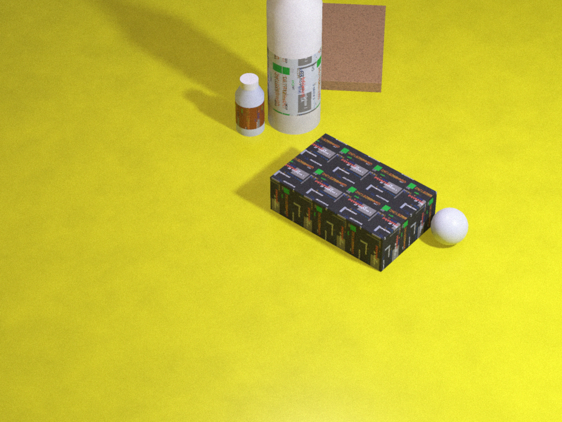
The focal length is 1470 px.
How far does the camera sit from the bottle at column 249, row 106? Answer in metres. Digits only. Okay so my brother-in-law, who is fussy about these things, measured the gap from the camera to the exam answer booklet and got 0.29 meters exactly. 2.39
